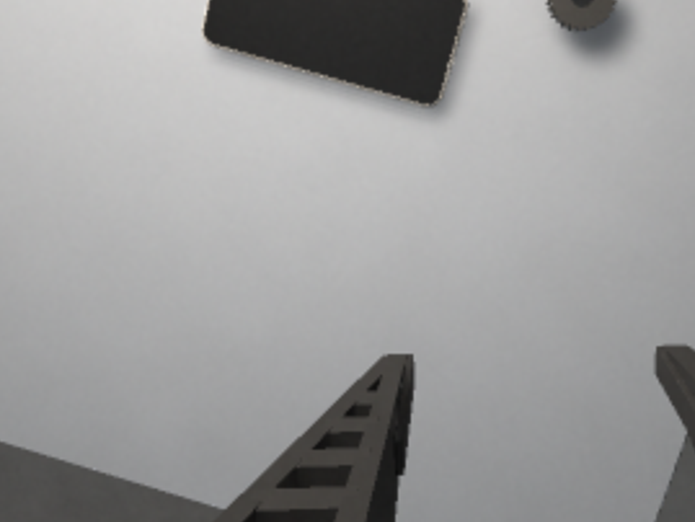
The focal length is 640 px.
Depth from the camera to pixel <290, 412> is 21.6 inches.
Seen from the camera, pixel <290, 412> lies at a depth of 21.6 inches.
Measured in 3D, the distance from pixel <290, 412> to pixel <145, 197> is 7.9 inches.
